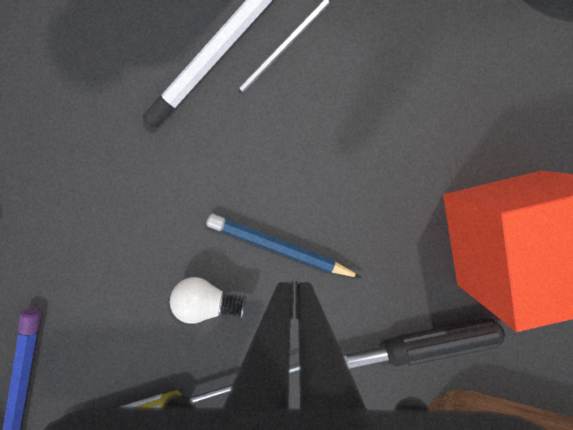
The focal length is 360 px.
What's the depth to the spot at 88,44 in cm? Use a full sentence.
In camera coordinates, the spot at 88,44 has a depth of 16.9 centimeters.

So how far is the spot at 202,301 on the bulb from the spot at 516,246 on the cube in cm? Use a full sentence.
The spot at 202,301 on the bulb and the spot at 516,246 on the cube are 13.7 centimeters apart.

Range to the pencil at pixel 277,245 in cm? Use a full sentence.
The distance between the lens and the pencil at pixel 277,245 is 18.4 centimeters.

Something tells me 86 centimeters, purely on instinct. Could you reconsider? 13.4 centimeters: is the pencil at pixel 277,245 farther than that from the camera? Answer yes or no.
yes

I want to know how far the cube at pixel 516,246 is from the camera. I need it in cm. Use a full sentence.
The range from the camera to the cube at pixel 516,246 is 13.9 centimeters.

